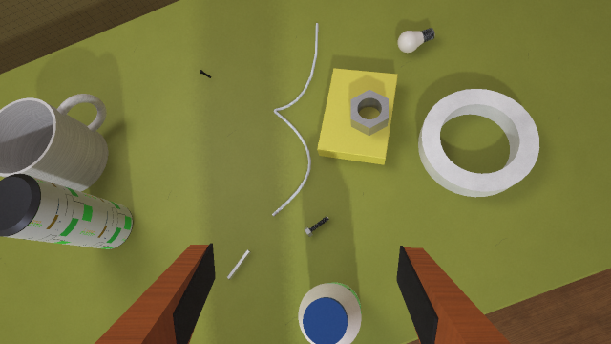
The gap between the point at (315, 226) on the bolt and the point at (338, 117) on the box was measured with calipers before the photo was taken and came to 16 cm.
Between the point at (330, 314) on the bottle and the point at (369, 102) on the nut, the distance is 30 cm.
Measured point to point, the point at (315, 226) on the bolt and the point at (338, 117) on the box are 16 cm apart.
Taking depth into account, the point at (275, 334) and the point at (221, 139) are 30 cm apart.
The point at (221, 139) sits 56 cm from the camera.
